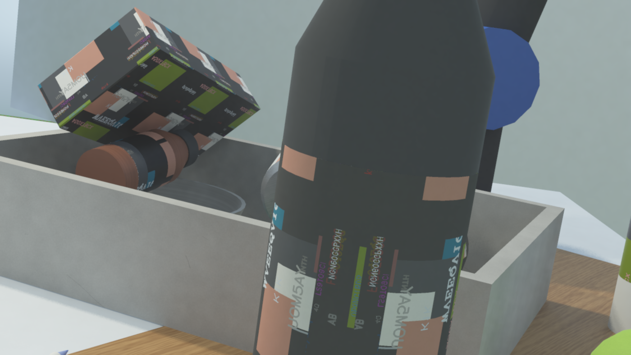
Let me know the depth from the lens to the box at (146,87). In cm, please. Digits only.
65.1
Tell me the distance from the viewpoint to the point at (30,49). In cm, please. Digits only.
515.7
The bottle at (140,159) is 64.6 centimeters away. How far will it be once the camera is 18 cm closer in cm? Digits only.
46.6
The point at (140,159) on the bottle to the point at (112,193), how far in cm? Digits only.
8.9
